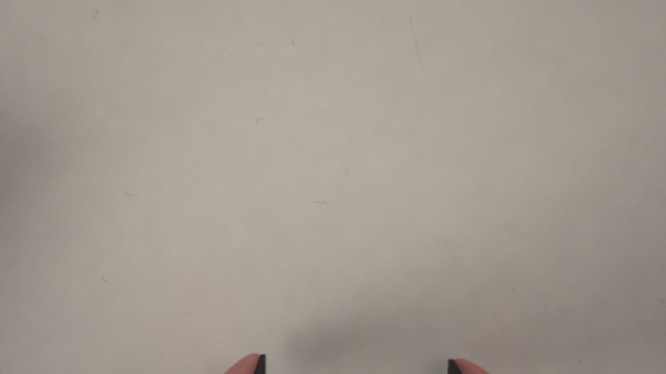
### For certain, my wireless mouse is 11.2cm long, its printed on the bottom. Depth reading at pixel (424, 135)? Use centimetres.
13.9cm

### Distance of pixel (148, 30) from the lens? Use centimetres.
13.8cm

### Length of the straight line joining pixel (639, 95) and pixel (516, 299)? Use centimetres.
8.6cm

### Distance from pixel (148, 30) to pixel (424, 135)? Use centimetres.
10.7cm

